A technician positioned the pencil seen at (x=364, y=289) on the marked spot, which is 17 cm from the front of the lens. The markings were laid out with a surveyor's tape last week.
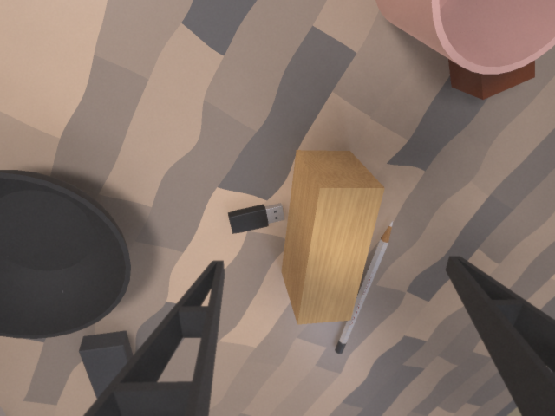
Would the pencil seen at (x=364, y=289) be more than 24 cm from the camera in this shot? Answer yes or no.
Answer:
No.
